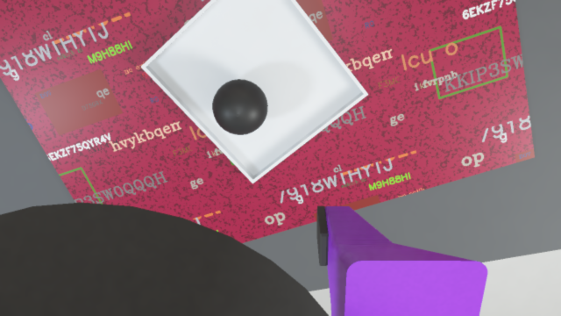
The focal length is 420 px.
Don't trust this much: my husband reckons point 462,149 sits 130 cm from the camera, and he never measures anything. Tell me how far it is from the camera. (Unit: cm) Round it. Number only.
48
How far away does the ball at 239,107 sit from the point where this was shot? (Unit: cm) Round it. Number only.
41
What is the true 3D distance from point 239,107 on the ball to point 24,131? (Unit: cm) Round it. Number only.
26
